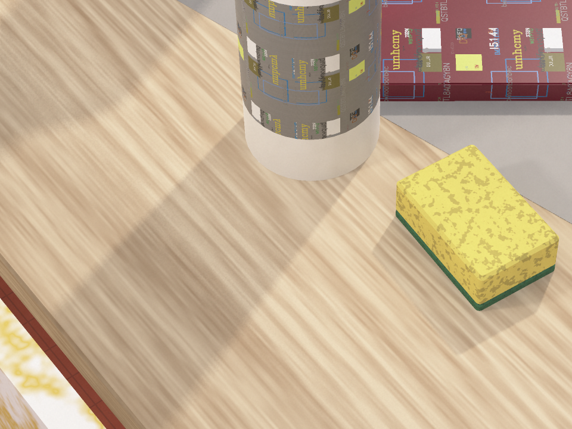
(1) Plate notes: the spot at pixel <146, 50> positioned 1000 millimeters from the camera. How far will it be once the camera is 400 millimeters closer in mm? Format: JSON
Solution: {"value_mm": 600}
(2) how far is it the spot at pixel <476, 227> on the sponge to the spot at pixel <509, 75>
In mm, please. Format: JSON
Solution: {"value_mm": 121}
